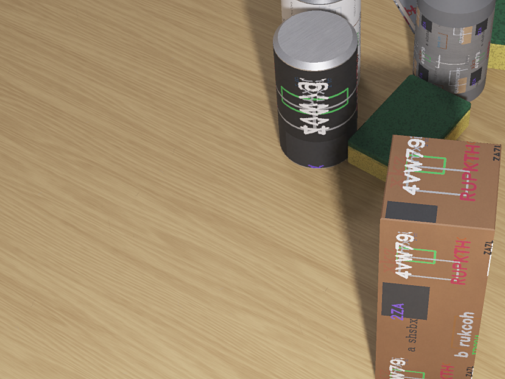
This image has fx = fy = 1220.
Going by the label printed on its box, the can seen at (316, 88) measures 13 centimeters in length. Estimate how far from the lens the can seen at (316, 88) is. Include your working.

True span = 13.0 cm (given)
Edge pixels: (315, 10), (315, 168)
Span in pixels = 168 - 10 = 158 px
Depth = focal length * true span / span in pixels = 1220 * 13.0 / 158 = 100.4 cm
